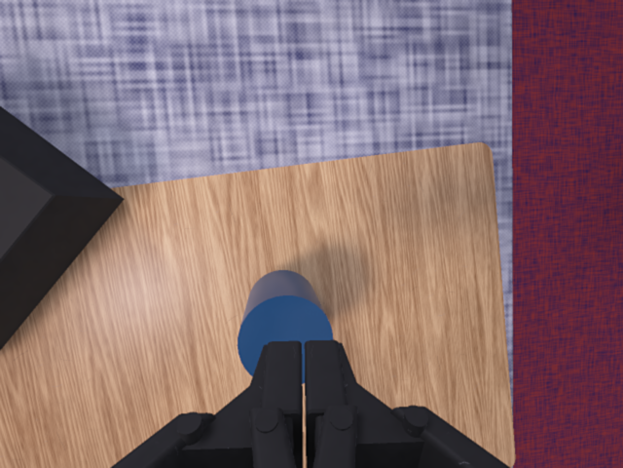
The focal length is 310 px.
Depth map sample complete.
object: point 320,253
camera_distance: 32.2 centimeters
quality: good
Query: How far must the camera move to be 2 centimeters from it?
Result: It works out to 30.2 centimeters.
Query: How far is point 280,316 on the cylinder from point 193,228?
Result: Straight line: 13.7 centimeters.
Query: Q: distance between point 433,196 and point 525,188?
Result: I get 137.7 centimeters.
